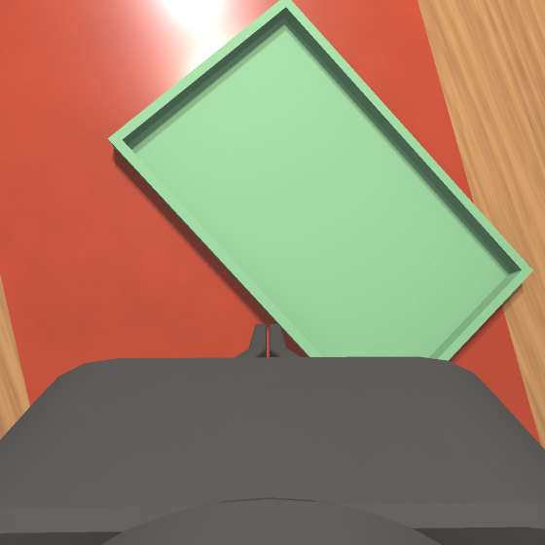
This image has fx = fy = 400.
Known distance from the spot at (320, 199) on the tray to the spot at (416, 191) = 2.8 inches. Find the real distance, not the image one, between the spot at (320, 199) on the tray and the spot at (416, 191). 2.8 inches
